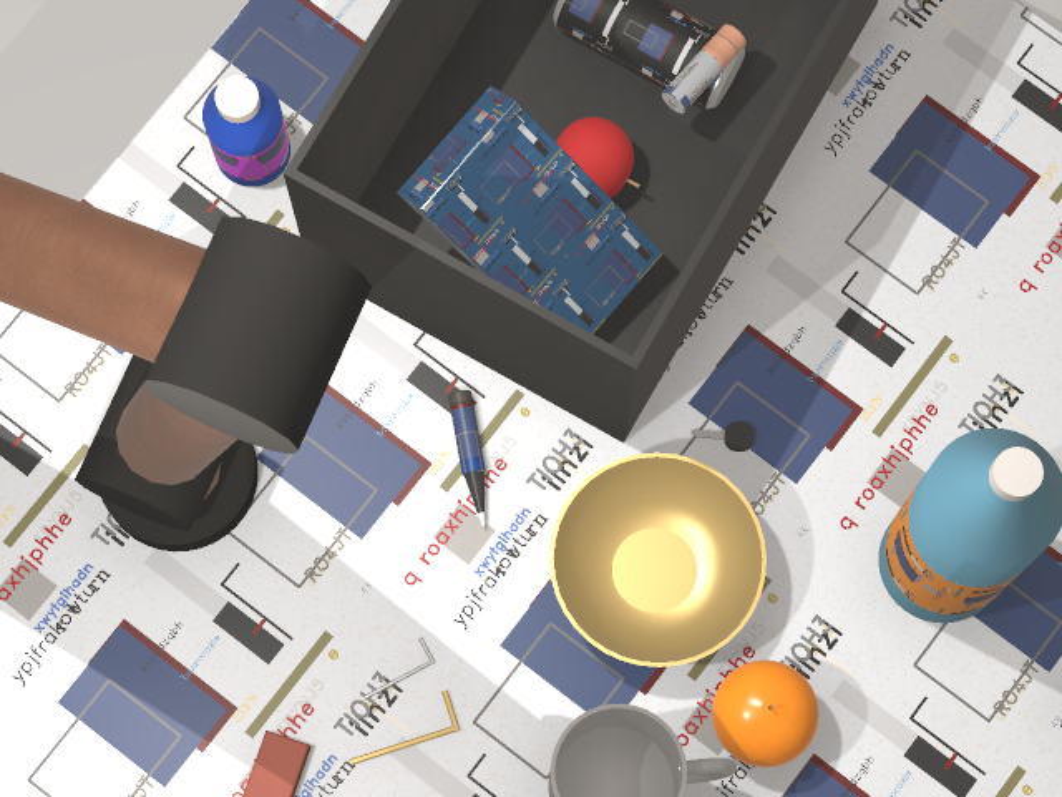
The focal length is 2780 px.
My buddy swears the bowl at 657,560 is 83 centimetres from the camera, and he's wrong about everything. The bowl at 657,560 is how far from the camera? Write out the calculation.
Actual span ≈ 14.6 cm
Edge pixels: (582, 634), (733, 484)
Apparent span = √((733 − 582)² + (634 − 484)²) = 213 px
Distance = focal length × actual span ÷ apparent span = 2780 × 14.6 ÷ 213 = 190.6 cm
